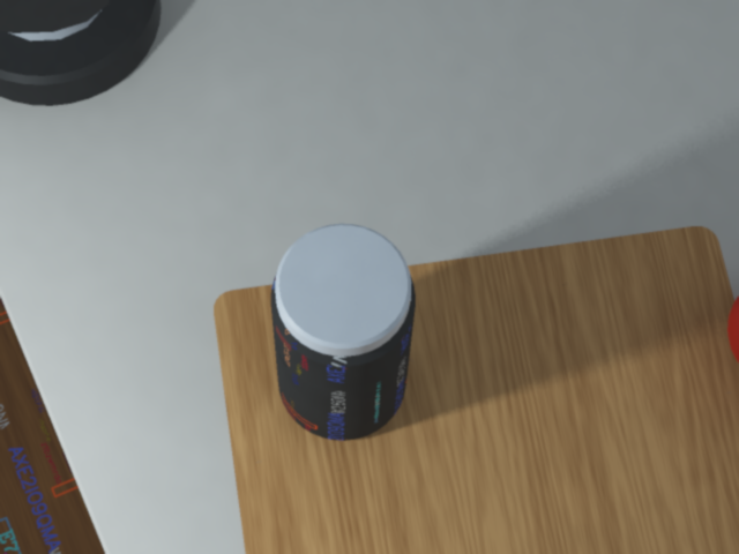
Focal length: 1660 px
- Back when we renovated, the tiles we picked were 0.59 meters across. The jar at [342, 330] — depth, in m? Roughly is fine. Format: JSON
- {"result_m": 0.85}
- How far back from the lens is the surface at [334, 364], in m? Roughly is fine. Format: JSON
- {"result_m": 0.86}
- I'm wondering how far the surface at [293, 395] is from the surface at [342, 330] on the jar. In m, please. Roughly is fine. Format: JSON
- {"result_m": 0.1}
